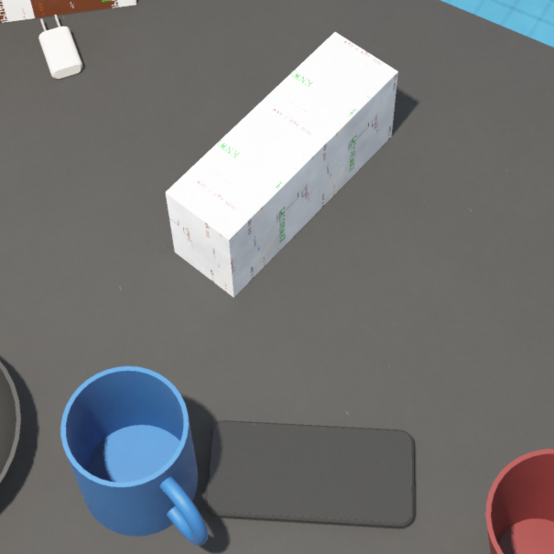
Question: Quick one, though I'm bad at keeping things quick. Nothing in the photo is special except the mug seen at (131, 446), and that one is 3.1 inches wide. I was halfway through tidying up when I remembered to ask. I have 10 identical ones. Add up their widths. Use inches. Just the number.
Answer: 31

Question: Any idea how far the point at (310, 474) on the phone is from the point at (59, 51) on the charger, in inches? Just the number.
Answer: 16.5

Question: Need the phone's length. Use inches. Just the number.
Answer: 5.5

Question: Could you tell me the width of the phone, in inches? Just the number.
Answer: 2.7

